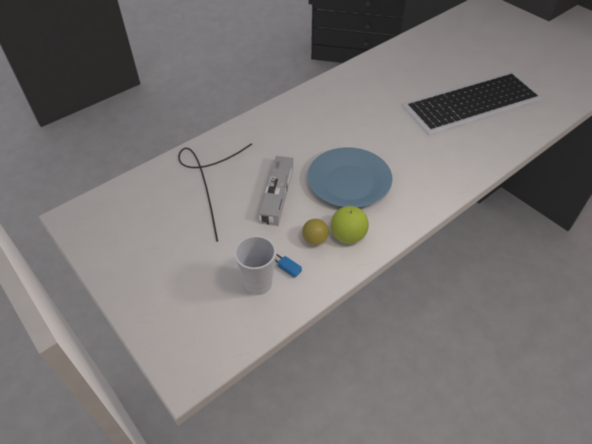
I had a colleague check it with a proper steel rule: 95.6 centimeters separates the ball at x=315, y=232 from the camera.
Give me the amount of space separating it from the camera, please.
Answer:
You said it's 95.6 centimeters.
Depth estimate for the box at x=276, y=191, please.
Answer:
Depth: 104 centimeters.
